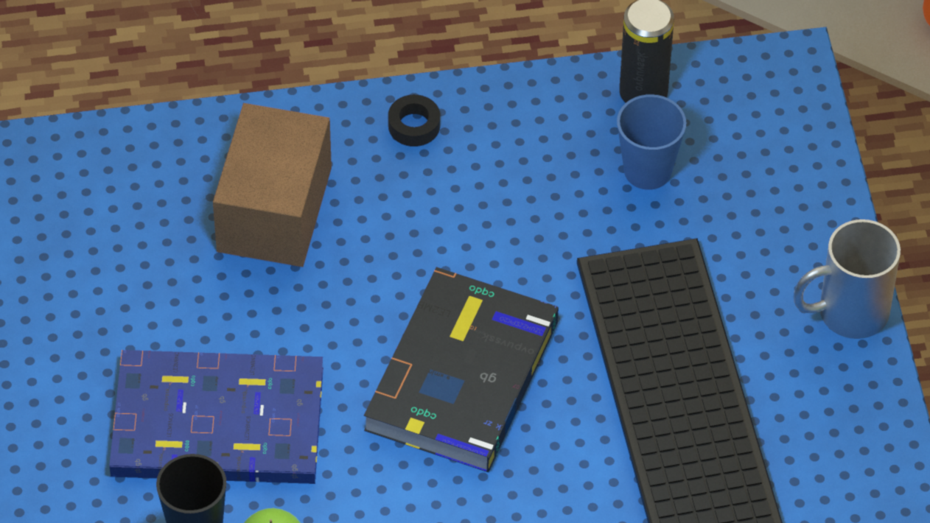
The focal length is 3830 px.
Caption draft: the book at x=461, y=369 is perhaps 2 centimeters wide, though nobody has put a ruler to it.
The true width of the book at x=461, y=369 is 14 centimeters.
